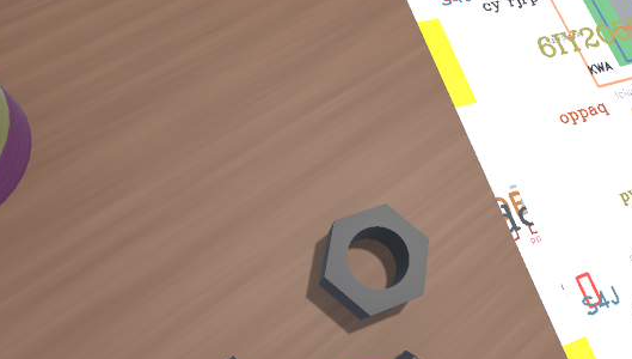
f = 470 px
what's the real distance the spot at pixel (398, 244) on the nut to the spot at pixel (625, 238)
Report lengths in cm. 9.8 cm
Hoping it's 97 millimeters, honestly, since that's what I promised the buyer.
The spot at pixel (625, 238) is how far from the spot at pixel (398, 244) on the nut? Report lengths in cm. 9.8 cm
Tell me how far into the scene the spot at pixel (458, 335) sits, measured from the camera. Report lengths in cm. 15.9 cm
